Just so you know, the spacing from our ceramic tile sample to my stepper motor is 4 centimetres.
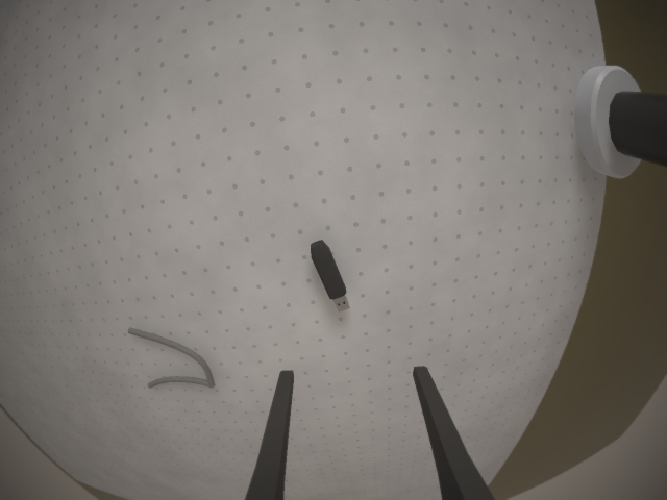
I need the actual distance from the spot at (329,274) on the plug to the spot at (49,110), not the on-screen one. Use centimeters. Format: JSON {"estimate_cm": 24.1}
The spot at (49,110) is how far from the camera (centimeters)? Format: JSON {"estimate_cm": 13}
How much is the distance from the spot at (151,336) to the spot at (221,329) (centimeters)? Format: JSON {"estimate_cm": 6.3}
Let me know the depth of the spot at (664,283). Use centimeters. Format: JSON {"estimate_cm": 128.4}
